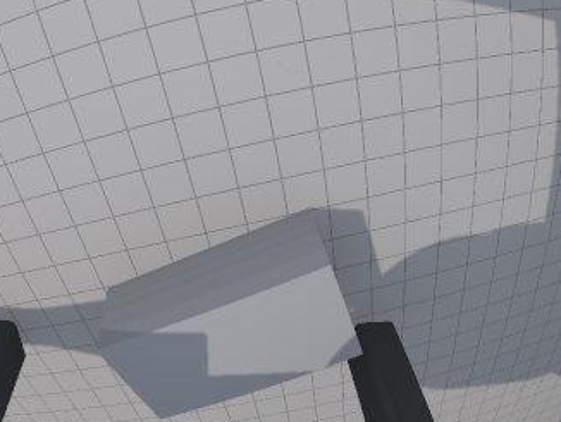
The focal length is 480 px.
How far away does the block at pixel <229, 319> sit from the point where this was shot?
~0.097 meters.
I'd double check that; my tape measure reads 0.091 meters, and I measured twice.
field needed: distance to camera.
0.091 meters.
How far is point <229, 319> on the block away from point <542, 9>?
~0.093 meters.
